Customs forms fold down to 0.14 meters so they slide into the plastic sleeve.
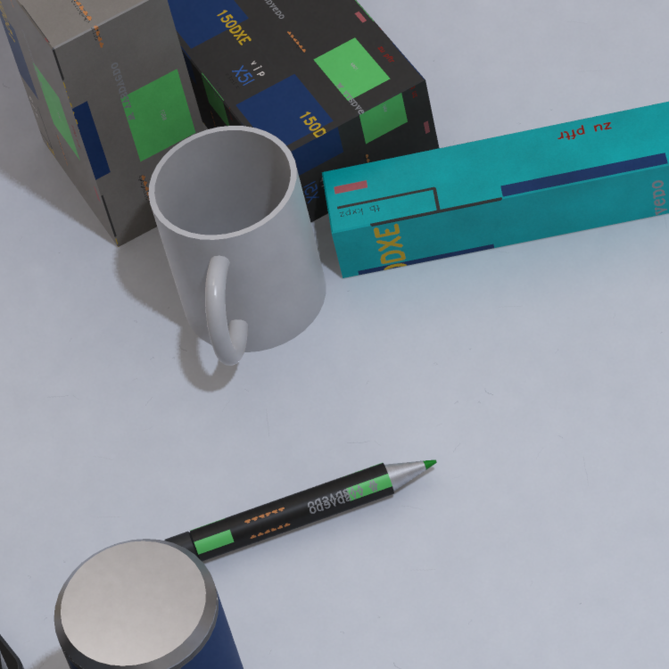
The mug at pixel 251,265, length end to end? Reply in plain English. The span of the mug at pixel 251,265 along its longest direction is 0.12 meters.
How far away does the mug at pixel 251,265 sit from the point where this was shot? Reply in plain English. The mug at pixel 251,265 has a depth from the camera of 1.51 meters.
